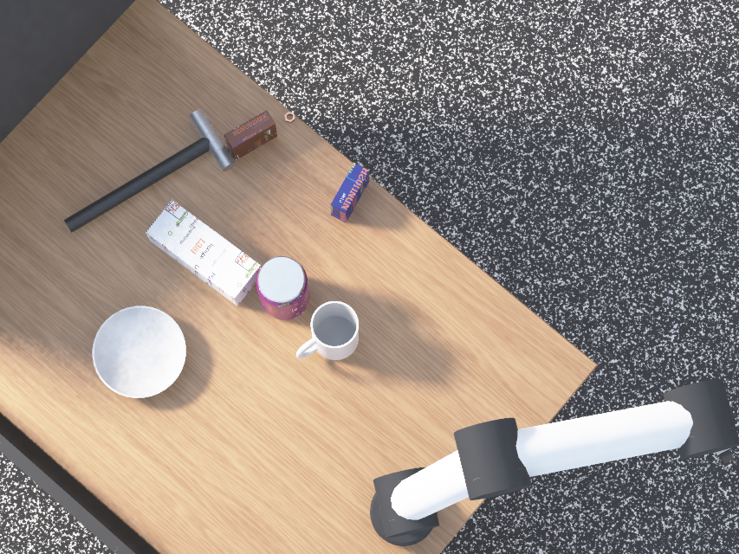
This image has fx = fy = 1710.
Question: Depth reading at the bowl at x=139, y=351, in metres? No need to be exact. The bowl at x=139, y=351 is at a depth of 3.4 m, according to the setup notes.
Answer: 3.4 m from the camera.

